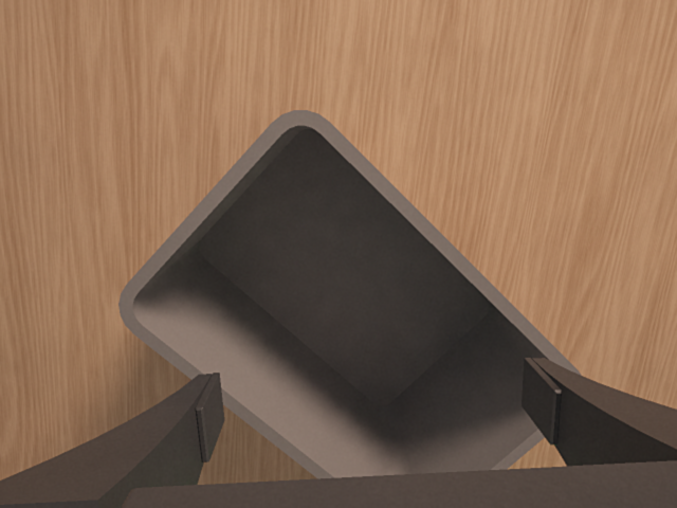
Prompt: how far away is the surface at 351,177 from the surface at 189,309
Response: about 94mm

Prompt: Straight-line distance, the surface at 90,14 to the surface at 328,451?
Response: about 207mm

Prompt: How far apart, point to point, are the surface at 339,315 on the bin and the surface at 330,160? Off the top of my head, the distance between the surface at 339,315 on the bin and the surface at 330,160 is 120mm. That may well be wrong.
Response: about 77mm

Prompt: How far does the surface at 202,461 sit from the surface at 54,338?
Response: about 162mm

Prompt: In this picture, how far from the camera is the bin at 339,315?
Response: about 236mm

